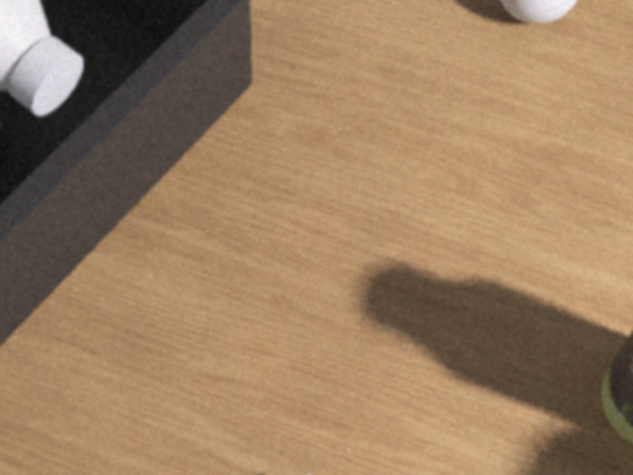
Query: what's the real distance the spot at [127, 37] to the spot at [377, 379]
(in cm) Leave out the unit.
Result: 20.6
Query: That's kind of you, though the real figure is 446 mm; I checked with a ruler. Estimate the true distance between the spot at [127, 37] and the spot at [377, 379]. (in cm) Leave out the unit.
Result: 44.6
